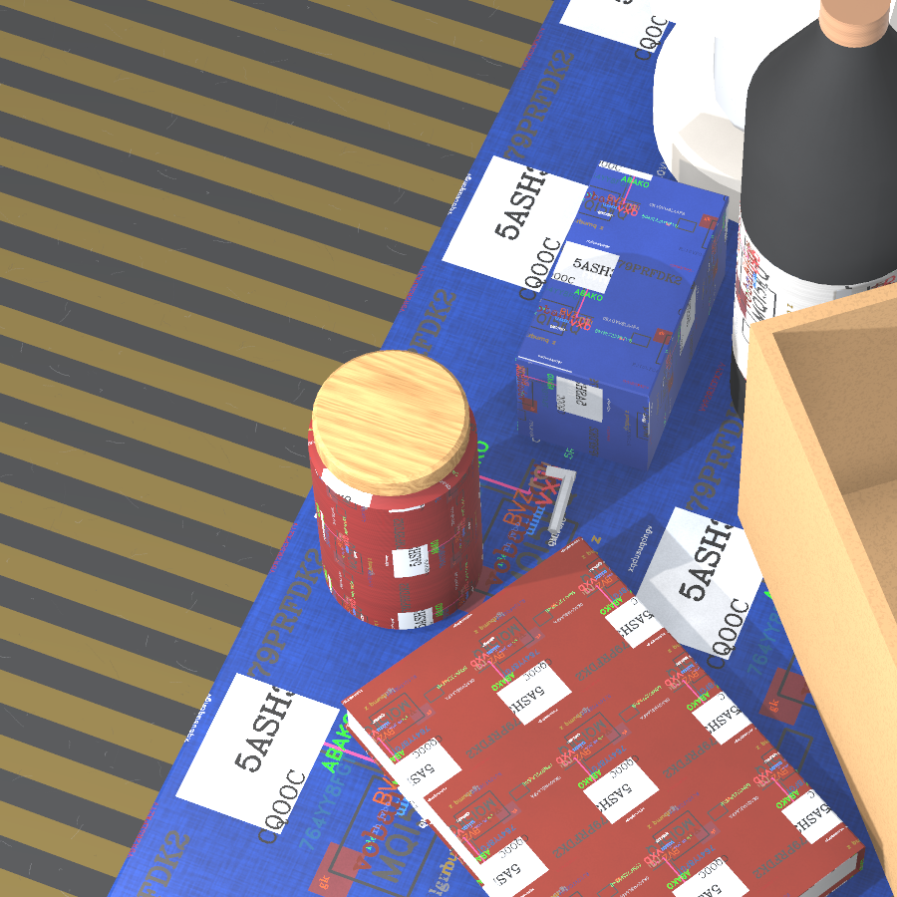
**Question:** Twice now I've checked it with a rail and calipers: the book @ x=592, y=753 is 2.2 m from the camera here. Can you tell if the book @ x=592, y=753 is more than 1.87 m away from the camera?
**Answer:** yes

